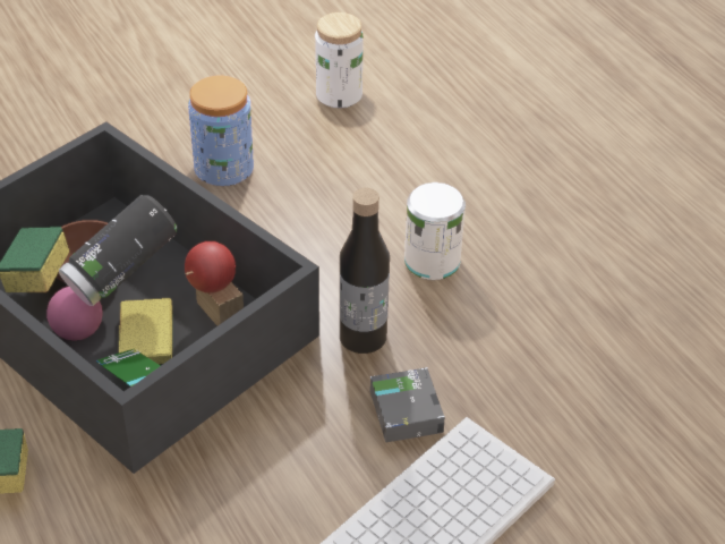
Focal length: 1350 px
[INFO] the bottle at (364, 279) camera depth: 5.2 feet
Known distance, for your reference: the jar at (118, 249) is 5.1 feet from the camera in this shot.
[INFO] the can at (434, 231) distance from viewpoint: 5.4 feet
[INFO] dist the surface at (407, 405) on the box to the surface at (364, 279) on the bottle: 0.5 feet
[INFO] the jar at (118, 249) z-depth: 5.1 feet
